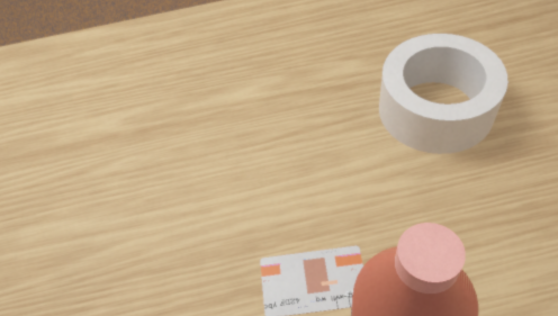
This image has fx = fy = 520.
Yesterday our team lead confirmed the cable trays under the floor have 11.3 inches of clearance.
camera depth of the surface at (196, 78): 23.2 inches
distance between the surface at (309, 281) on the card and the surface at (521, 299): 6.6 inches
